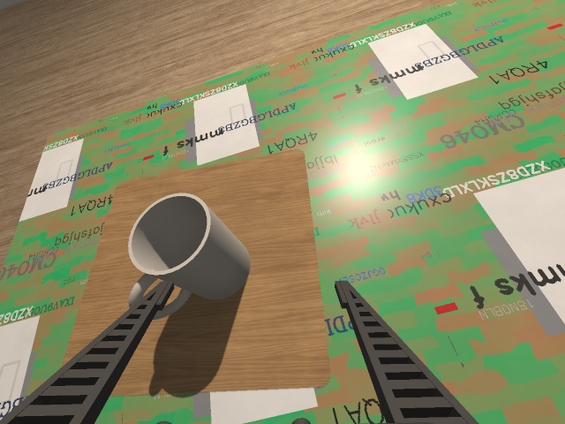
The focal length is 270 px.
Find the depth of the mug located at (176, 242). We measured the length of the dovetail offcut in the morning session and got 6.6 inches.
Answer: Estimated at 10.9 inches.
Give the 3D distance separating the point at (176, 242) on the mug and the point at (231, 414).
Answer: Looks like 6.5 inches.
